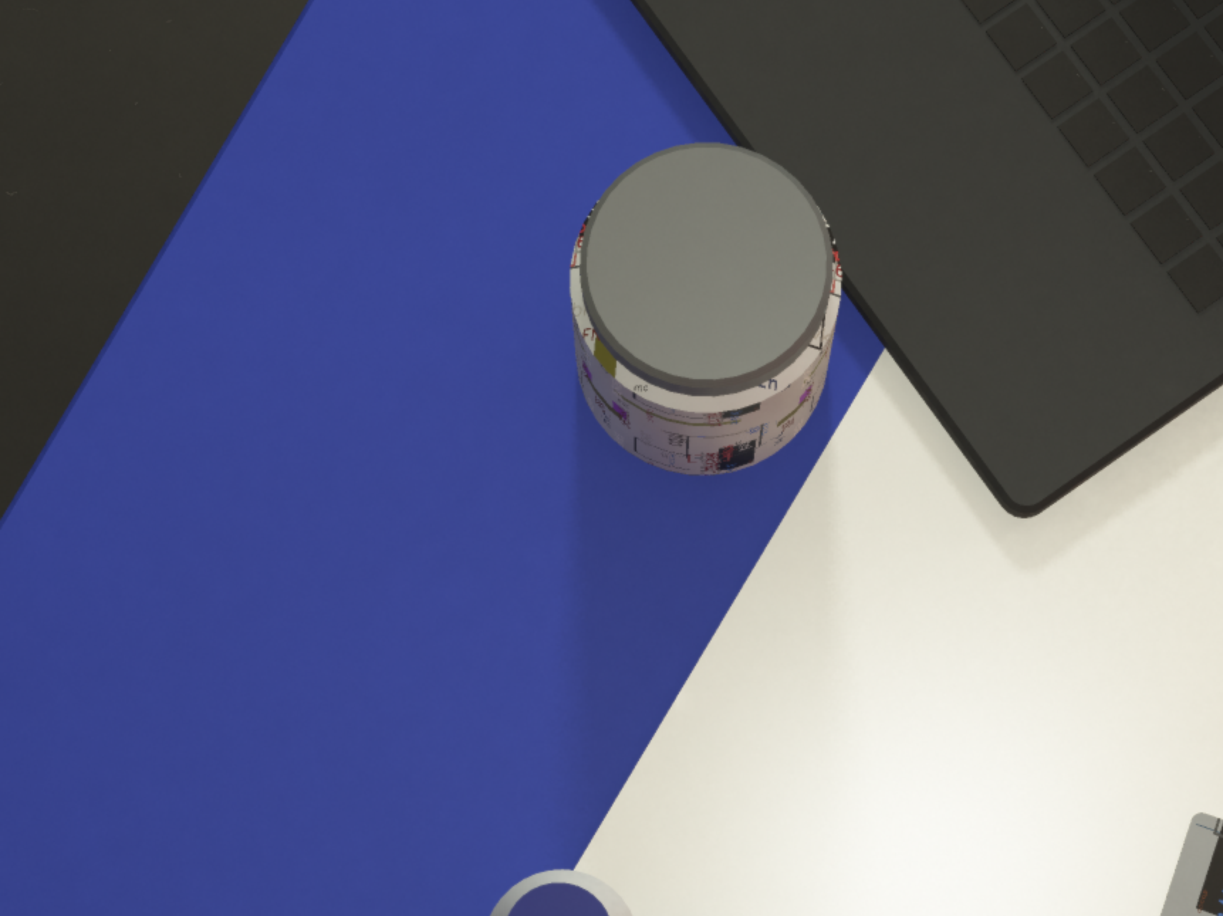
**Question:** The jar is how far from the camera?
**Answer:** 1.137 meters.

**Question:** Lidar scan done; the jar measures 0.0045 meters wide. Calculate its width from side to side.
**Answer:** 0.0045 meters can't be right. It looks like about 0.076 meters.

